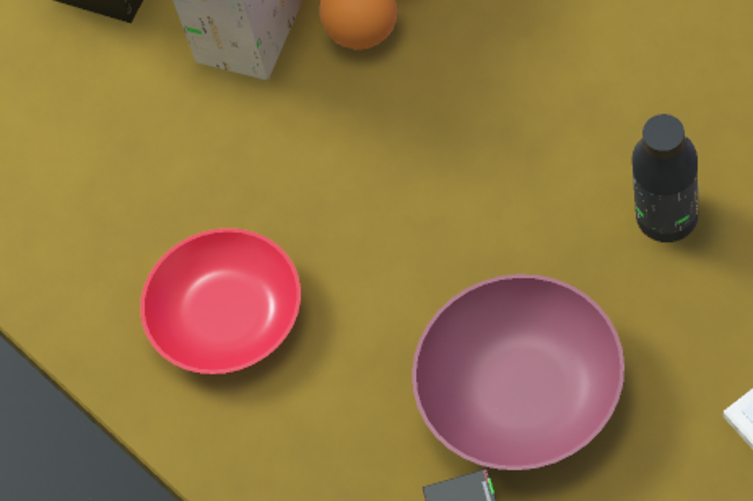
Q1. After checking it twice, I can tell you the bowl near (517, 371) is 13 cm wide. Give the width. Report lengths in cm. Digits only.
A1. 13

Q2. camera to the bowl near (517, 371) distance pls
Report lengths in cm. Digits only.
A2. 153

